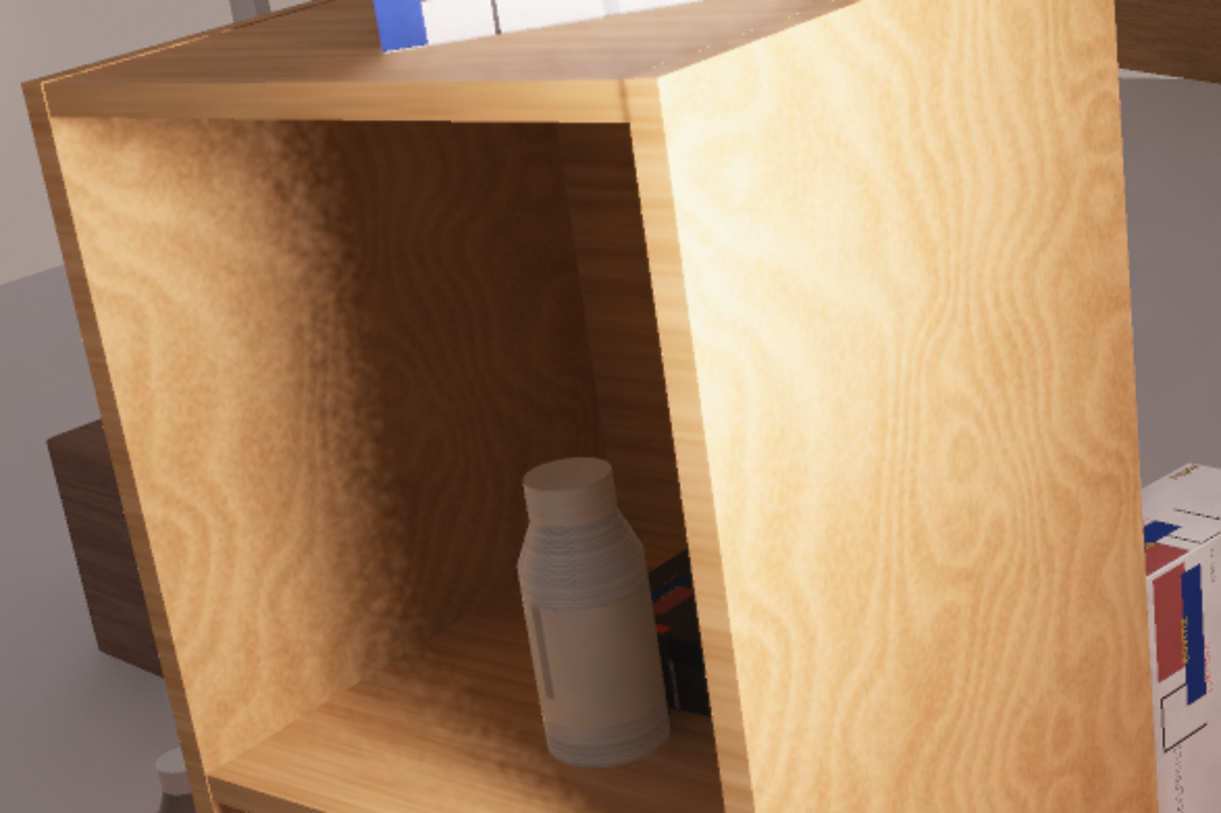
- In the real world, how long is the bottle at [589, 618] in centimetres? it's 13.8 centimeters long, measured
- 13.8 cm
